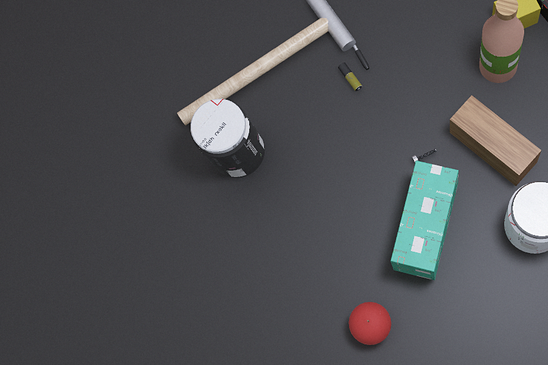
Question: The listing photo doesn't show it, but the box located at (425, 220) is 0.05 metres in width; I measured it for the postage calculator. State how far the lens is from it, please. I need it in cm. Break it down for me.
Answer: True size = 5.0 cm (from the question)
Edge pixels: (402, 214), (447, 225)
Size in the image = sqrt((447 - 402)^2 + (225 - 214)^2) = 46 px
Focal length: about 950 px
Distance = focal length * true size / size in the image = 950 * 5.0 / 46 = 103.3 cm
